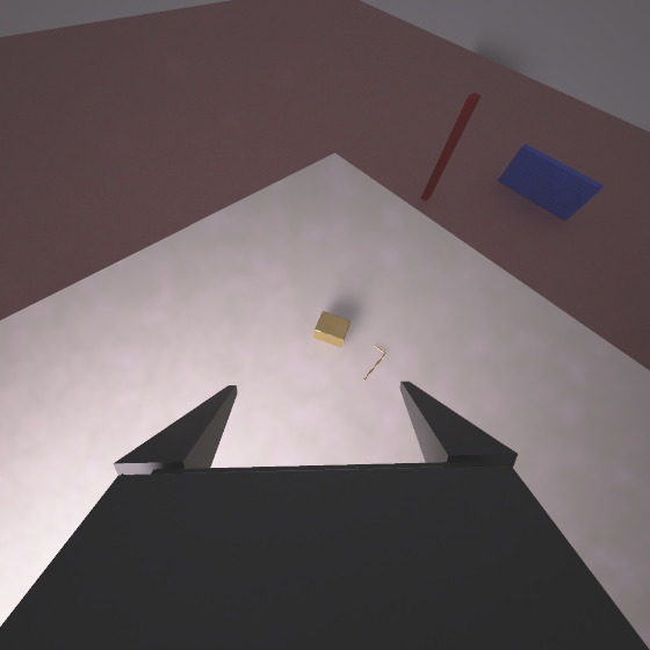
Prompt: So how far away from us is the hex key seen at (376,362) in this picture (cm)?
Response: 49.4 cm.

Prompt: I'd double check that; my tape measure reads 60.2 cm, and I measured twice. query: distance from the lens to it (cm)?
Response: 60.2 cm.

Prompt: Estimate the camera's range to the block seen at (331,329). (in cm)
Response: 58.3 cm.

